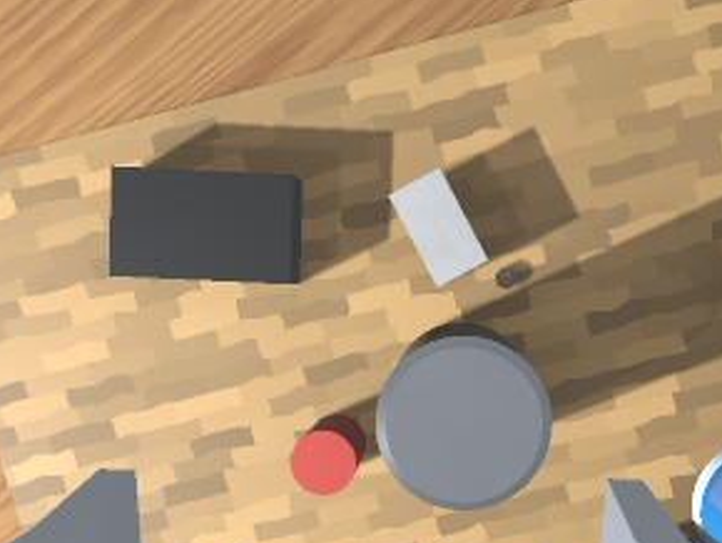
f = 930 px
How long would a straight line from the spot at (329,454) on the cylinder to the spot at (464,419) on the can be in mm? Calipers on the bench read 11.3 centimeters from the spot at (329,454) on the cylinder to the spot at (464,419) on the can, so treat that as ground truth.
Using the given value, 113 mm.
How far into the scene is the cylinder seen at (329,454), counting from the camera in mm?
The camera is 491 mm from the cylinder seen at (329,454).
